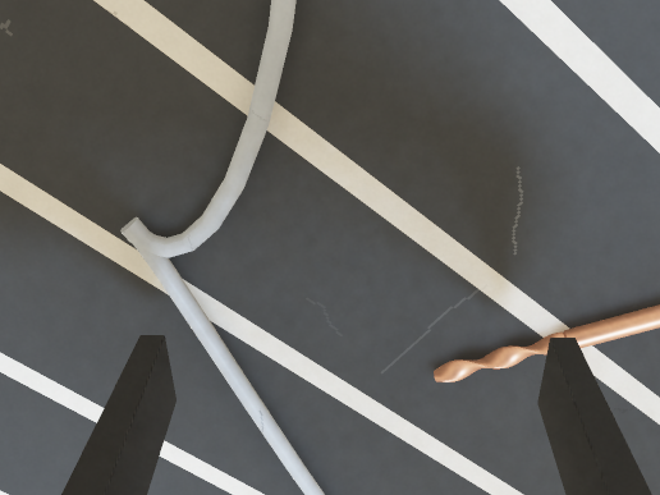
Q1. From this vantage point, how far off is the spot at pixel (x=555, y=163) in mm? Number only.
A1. 155

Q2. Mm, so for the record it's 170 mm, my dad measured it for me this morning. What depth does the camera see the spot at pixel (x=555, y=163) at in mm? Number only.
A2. 170

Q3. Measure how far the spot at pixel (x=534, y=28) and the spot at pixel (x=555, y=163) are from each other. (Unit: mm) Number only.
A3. 33

